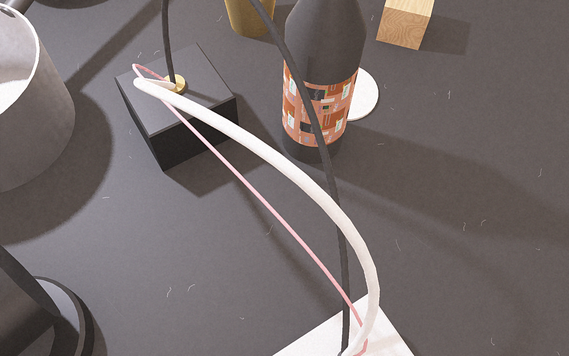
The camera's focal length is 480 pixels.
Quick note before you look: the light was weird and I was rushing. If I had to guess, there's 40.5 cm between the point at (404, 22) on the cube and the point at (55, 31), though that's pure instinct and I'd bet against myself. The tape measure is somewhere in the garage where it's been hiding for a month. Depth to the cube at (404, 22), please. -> 65 cm
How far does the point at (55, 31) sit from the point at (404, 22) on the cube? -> 48.9 cm
